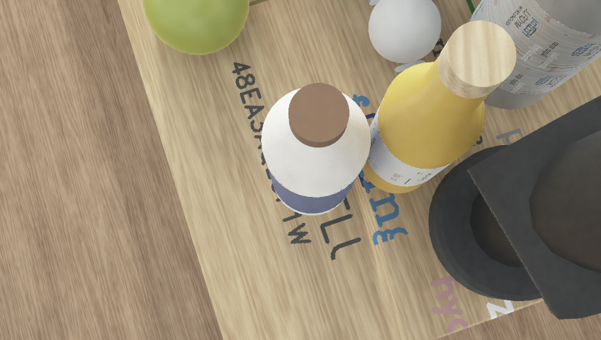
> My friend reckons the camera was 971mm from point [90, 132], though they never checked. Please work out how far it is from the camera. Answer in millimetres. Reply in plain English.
The camera depth at point [90, 132] is 1191 millimetres.
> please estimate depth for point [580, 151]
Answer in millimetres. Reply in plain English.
Point [580, 151] sits 246 millimetres from the camera.
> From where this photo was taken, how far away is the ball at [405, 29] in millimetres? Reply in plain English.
In camera coordinates, the ball at [405, 29] has a depth of 447 millimetres.
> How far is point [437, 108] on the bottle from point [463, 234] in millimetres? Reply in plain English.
Taking depth into account, point [437, 108] on the bottle and point [463, 234] are 170 millimetres apart.
